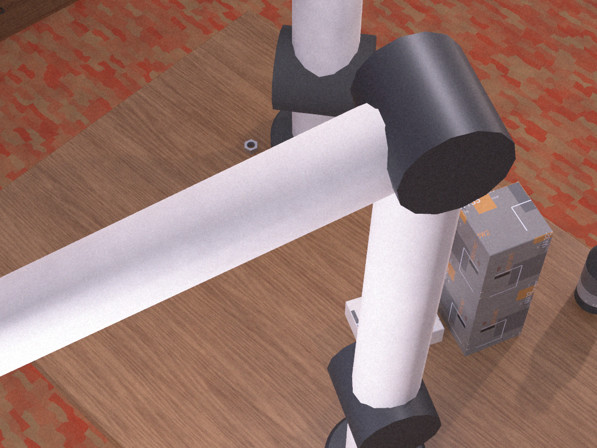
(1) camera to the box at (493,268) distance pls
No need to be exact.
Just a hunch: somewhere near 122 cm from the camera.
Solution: Approx. 113 cm
